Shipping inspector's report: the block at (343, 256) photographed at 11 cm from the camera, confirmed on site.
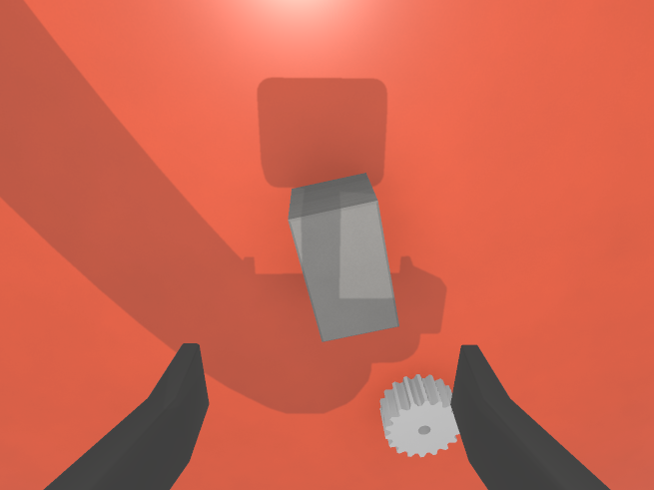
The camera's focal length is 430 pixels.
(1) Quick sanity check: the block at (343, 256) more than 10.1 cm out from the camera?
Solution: yep
